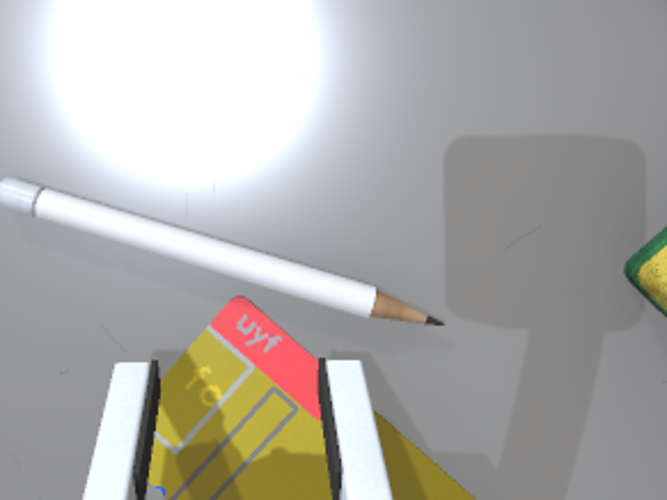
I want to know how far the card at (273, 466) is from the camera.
Roughly 17 centimetres.

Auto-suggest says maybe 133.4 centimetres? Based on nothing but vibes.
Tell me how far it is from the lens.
17 centimetres, roughly.

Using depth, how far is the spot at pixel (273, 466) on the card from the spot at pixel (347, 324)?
4.1 centimetres

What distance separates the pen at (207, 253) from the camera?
15.3 centimetres or so.

